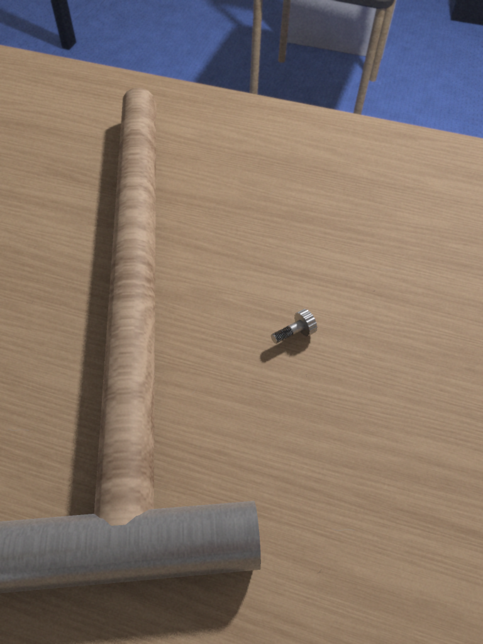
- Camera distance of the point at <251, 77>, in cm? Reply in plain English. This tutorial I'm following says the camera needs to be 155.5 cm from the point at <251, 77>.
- About 187.4 cm from the camera.
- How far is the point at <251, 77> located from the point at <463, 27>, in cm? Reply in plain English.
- Straight line: 120.2 cm.
